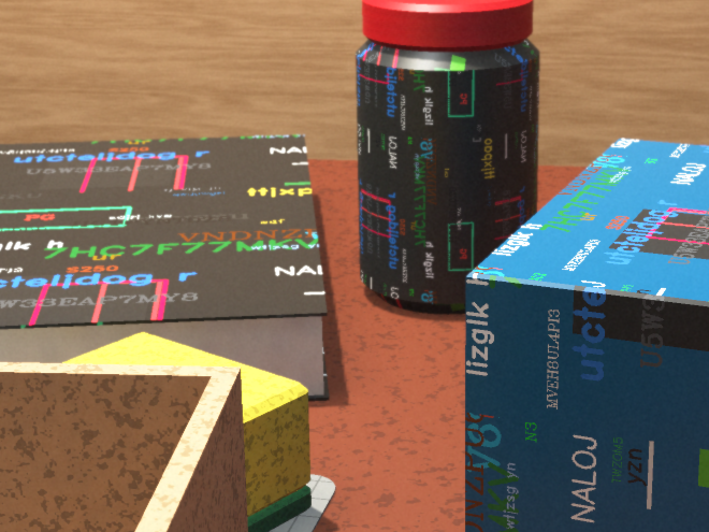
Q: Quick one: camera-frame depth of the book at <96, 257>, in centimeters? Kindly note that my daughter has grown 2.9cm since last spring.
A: 50.1 cm
